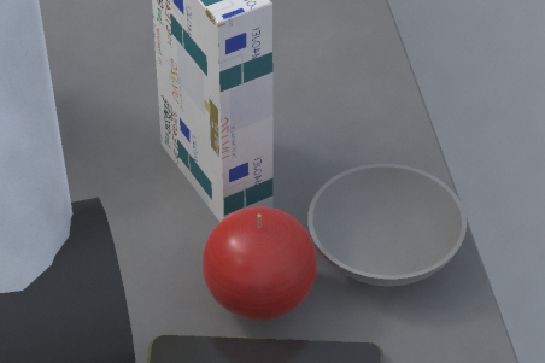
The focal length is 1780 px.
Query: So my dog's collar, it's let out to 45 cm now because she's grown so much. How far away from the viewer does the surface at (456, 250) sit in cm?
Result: 111.9 cm
